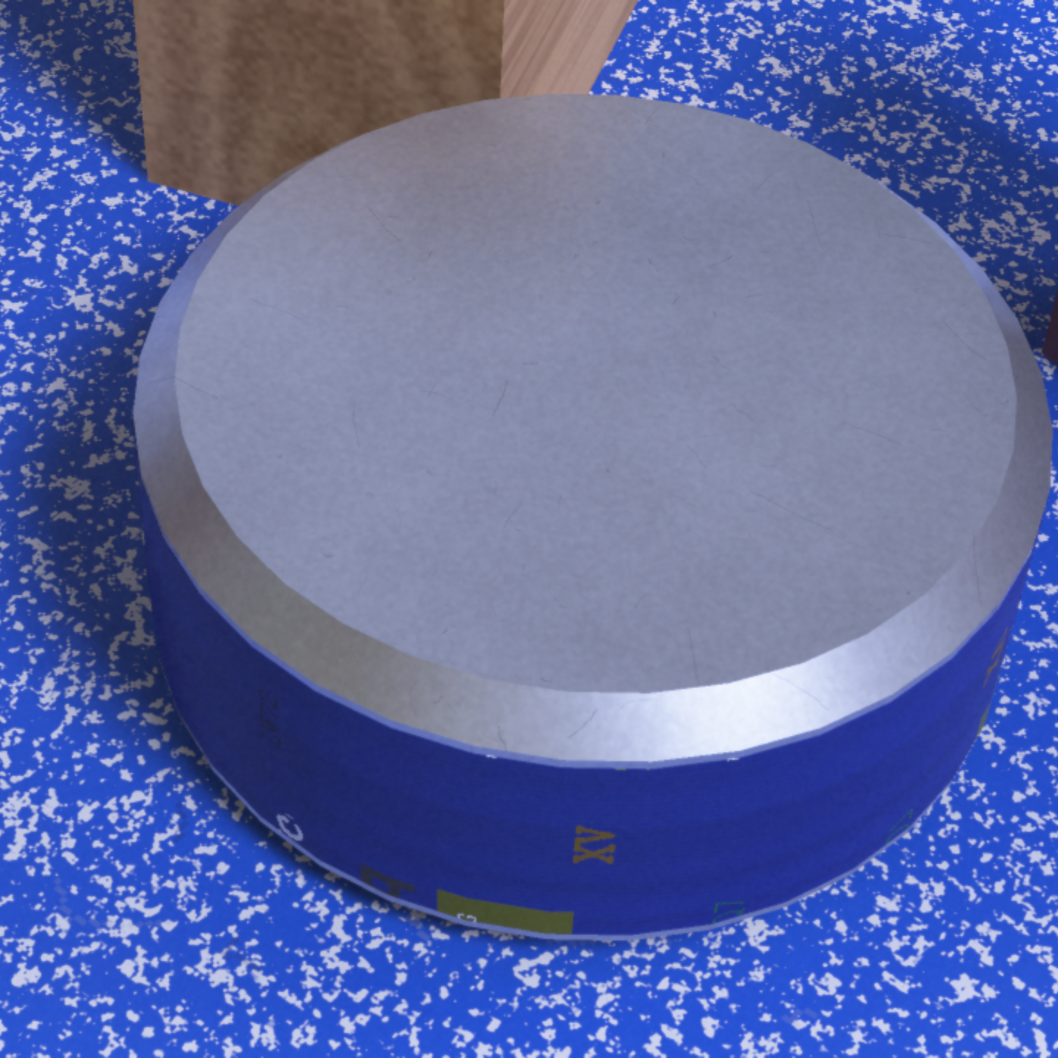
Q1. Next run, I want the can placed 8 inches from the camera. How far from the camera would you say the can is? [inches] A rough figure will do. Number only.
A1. 9

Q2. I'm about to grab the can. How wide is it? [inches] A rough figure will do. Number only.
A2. 3

